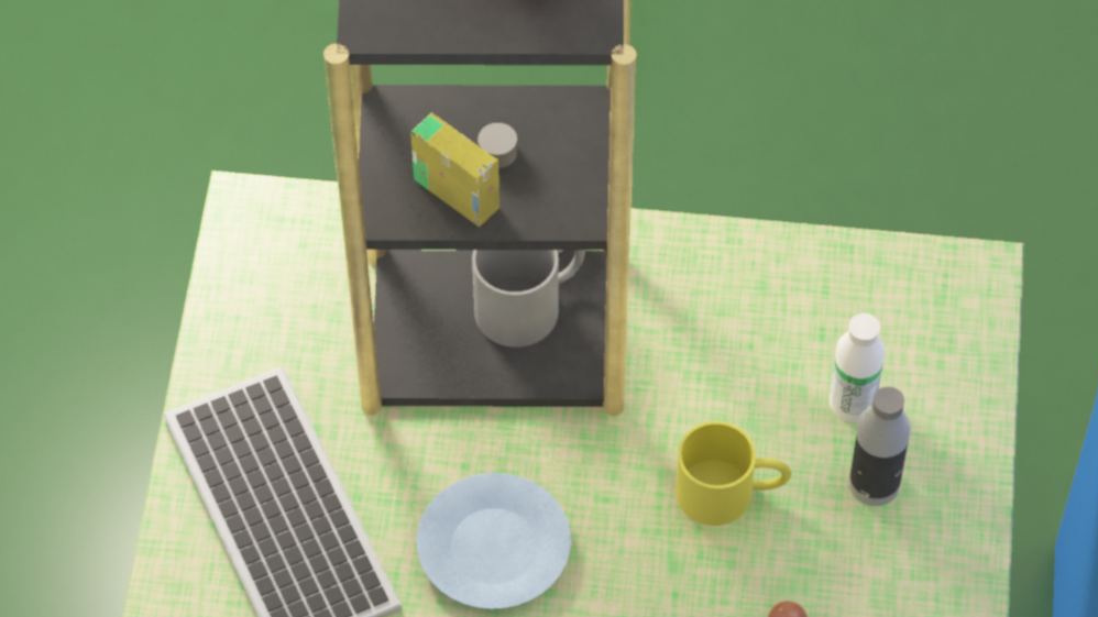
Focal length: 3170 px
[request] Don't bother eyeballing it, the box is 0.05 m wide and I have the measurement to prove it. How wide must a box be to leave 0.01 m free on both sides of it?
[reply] 0.07 m
